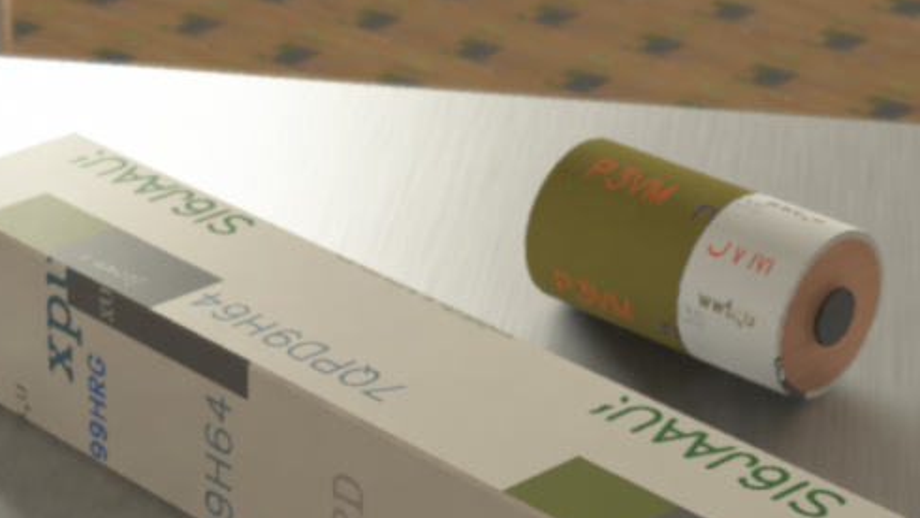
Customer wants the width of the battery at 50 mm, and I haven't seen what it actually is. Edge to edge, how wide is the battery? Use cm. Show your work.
Depth ≈ 54.5 cm
Edge pixels: (674, 345), (732, 184)
Size in the image = √((732 - 674)² + (345 - 184)²) = 171 px
Focal length ≈ 2910 px
Actual size = depth × size in the image / focal length = 54.5 × 171 / 2910 = 3.2 cm
